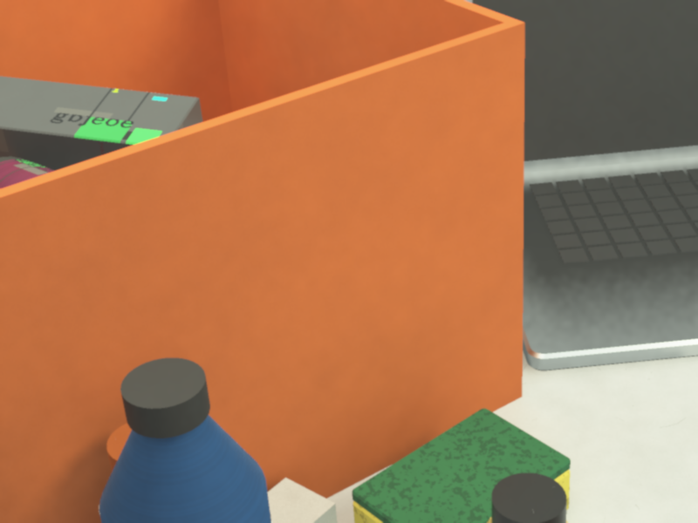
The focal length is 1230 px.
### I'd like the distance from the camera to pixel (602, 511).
Seen from the camera, pixel (602, 511) lies at a depth of 0.607m.

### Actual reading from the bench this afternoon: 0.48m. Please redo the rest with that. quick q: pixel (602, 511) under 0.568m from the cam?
yes

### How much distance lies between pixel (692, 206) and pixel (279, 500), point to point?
In the real scene, pixel (692, 206) and pixel (279, 500) are separated by 0.314m, point to point.

